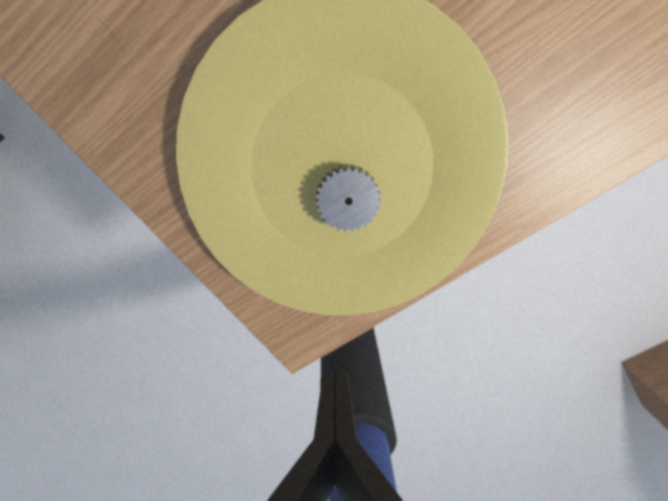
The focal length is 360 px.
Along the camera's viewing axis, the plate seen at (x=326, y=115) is 0.285 meters out.
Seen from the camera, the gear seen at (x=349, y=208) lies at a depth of 0.299 meters.
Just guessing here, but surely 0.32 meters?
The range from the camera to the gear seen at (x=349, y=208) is 0.299 meters.
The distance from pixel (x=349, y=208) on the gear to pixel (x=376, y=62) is 0.111 meters.
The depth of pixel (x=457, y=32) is 0.254 meters.
